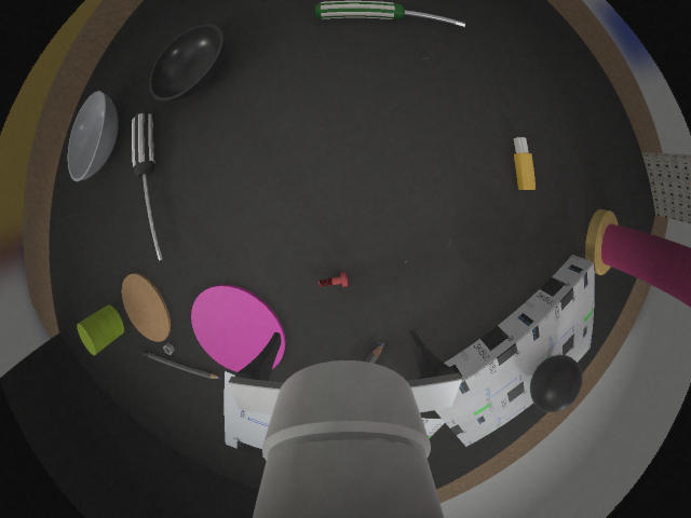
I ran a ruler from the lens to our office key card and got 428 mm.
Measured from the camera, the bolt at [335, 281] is 176 mm away.
